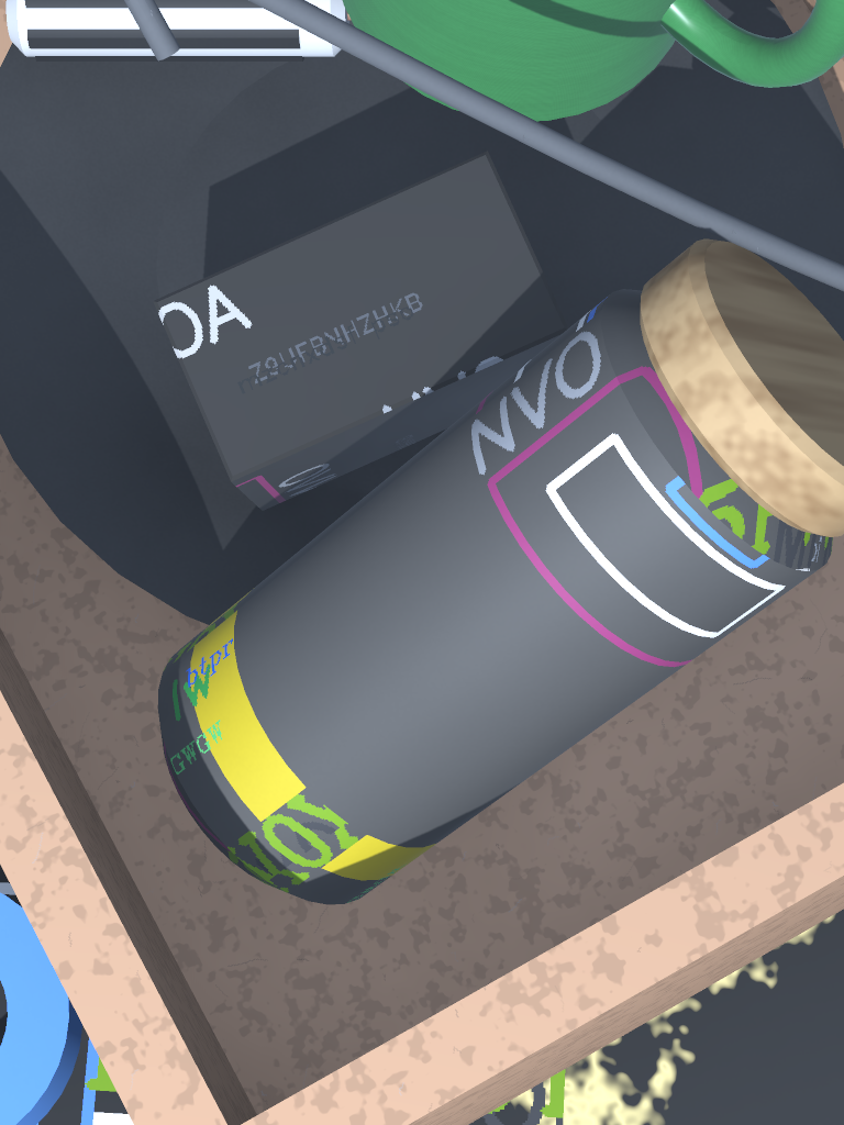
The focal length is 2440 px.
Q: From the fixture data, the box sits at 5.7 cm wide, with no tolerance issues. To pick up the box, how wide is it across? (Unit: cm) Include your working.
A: True size ≈ 5.7 cm, as given
There's nothing to calculate: the width is 5.7 cm.
